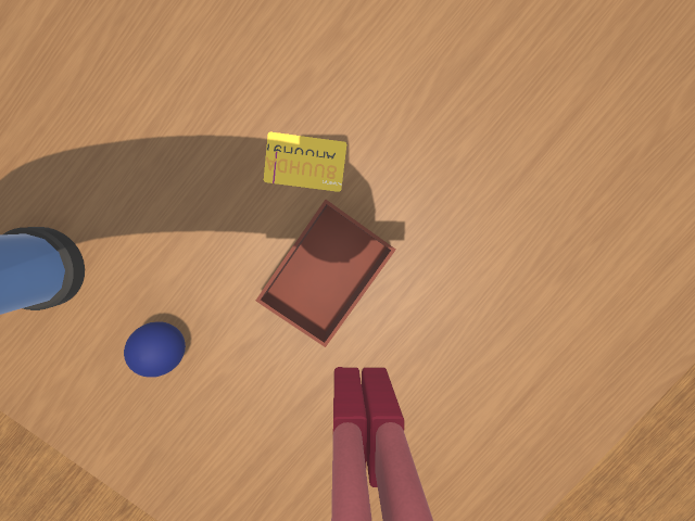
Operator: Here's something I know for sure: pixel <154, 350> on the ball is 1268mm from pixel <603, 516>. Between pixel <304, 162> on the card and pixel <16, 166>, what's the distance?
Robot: 246mm
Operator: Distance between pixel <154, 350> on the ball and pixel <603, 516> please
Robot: From what you told me, 1268mm.
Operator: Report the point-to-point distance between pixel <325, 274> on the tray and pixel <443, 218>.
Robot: Straight line: 117mm.
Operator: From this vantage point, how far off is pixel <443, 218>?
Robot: Depth: 312mm.
